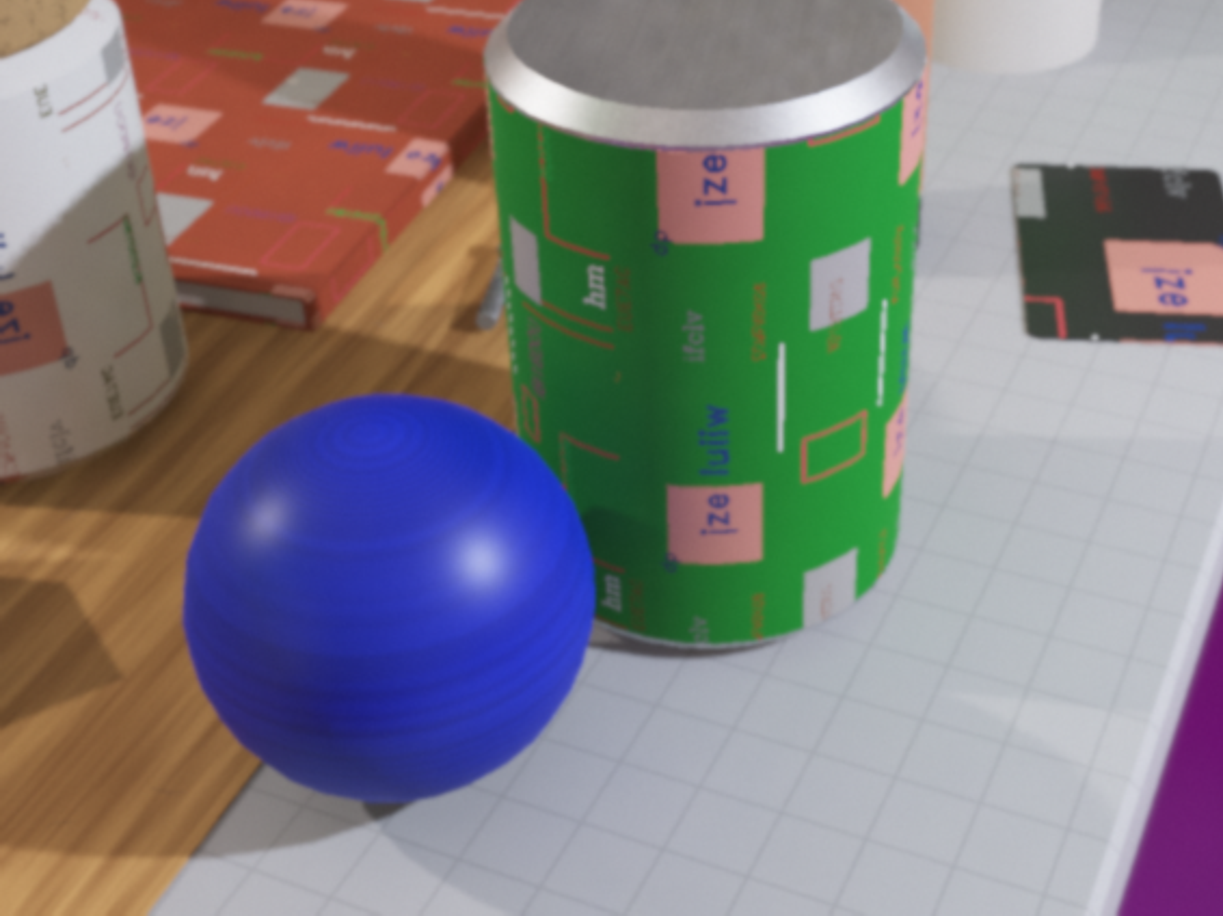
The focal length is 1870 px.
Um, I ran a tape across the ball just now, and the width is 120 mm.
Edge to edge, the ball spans 120 mm.
